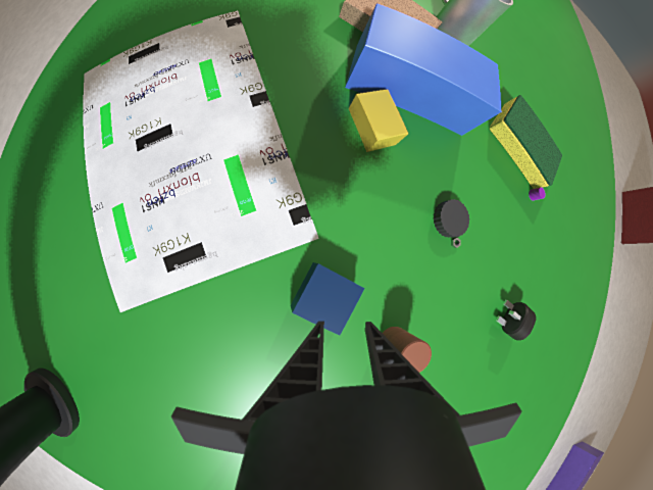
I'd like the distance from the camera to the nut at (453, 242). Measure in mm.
Around 271 millimetres.

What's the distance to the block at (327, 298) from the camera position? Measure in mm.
Around 218 millimetres.

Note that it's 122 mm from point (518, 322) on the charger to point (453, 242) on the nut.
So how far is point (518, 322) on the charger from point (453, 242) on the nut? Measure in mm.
122 millimetres.

